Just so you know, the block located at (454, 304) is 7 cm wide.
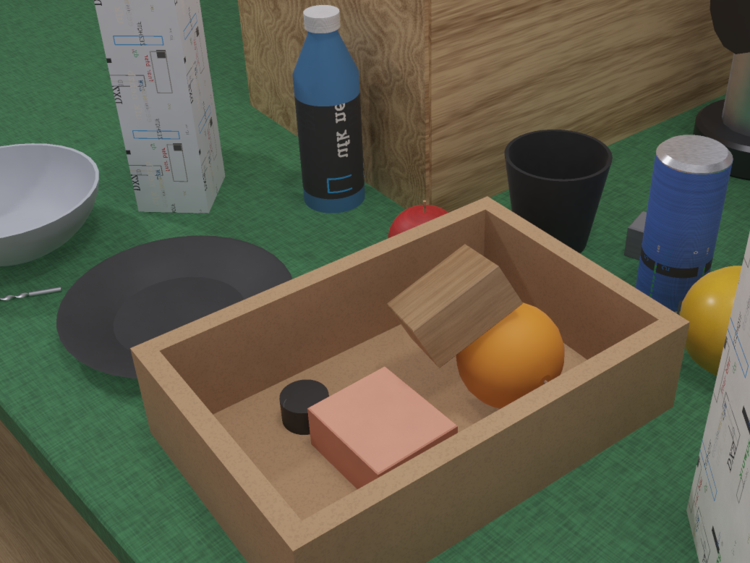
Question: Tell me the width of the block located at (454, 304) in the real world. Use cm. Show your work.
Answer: Real size = 7.0 cm, as given
So the width is 7.0 cm.
